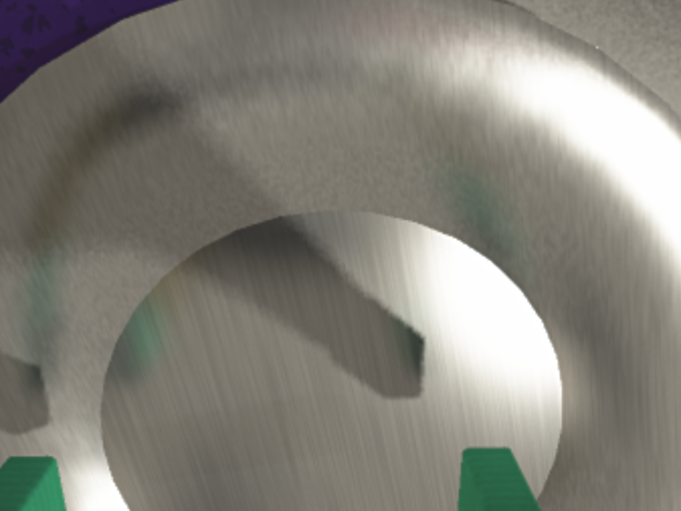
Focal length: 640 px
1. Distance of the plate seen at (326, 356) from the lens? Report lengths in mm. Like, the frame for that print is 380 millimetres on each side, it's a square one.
About 125 millimetres
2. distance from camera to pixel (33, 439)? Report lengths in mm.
About 120 millimetres
